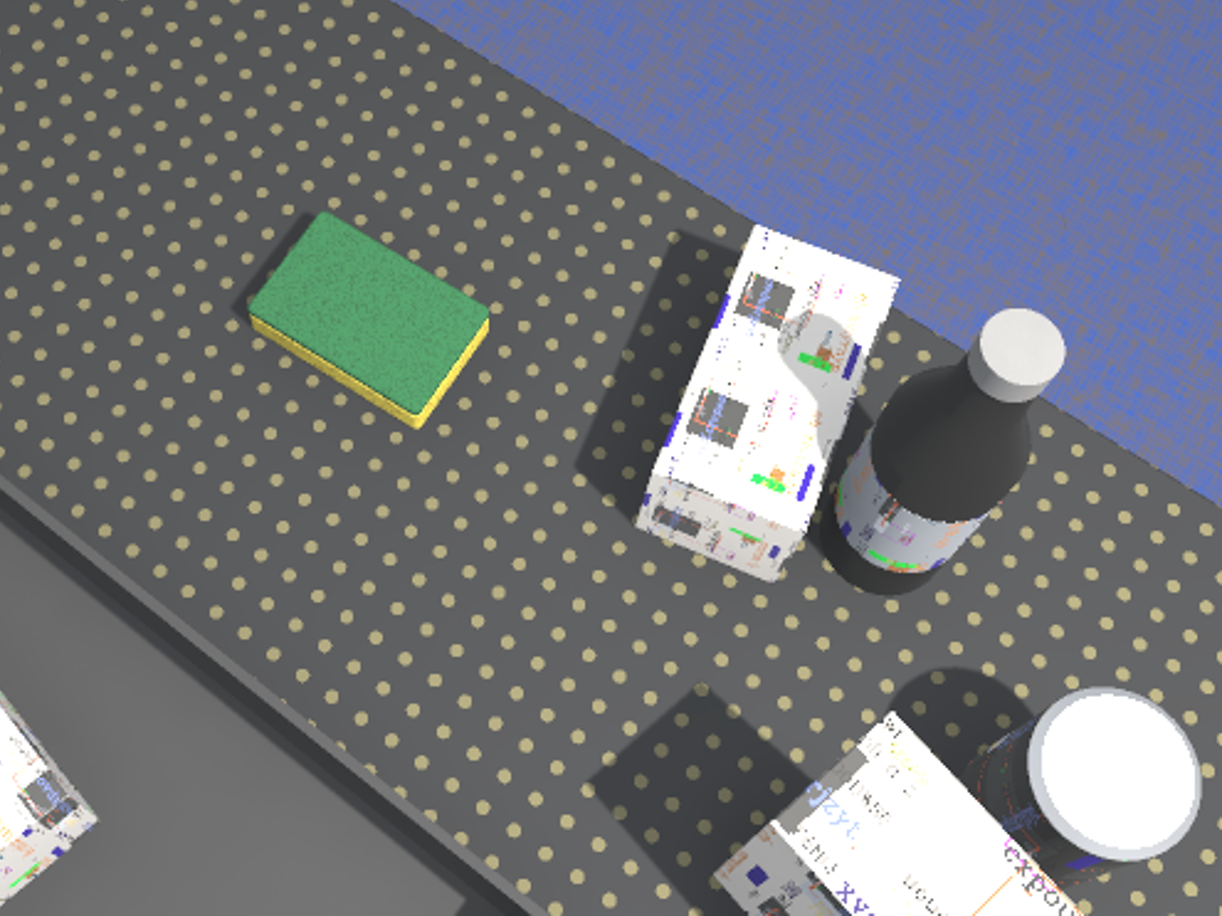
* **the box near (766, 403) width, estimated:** 6.9 centimetres
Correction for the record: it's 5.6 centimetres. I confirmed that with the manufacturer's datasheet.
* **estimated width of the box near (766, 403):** 5.6 centimetres
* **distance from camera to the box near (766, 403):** 65.2 centimetres
